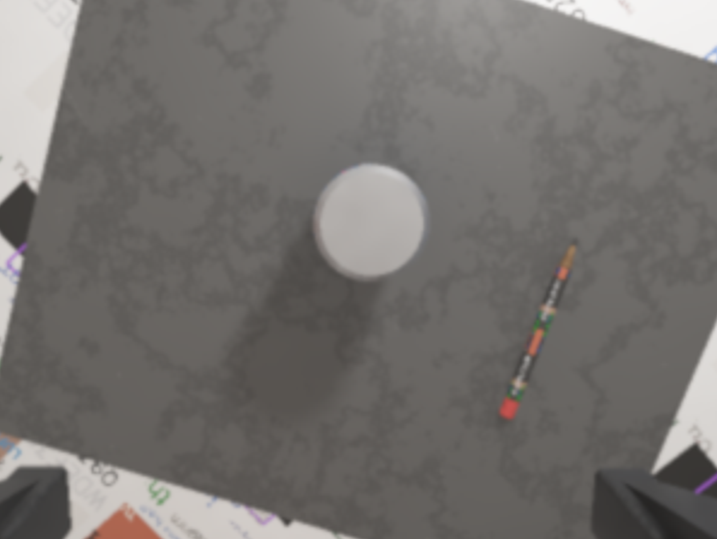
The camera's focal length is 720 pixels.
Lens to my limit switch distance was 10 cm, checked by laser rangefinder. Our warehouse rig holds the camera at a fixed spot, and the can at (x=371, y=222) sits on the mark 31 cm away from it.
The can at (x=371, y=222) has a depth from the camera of 31 cm.
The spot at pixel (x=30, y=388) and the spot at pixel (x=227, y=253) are 14 cm apart.
